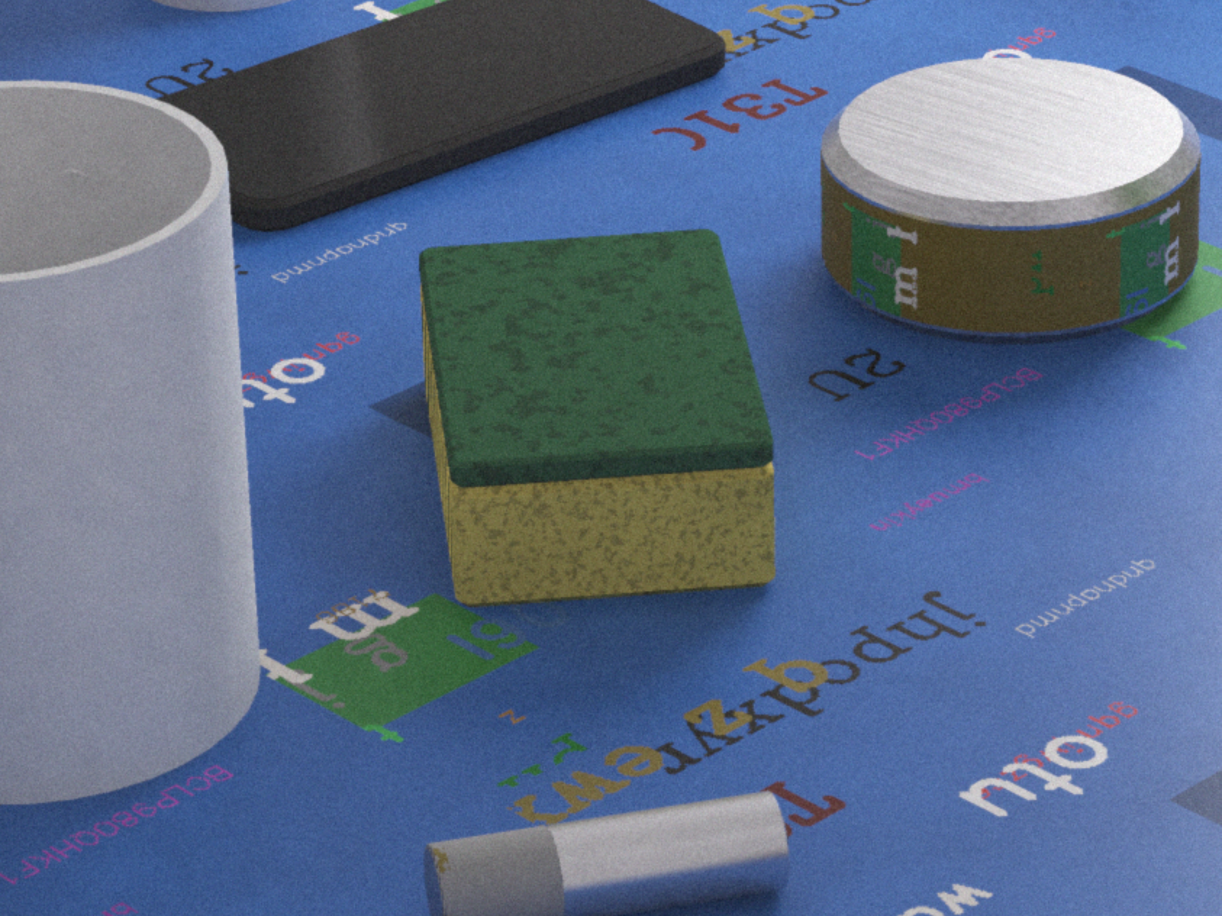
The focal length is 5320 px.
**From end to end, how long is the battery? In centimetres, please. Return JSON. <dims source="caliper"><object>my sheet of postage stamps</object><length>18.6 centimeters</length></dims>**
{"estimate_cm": 6.6}

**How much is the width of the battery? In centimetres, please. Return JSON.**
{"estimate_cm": 1.8}

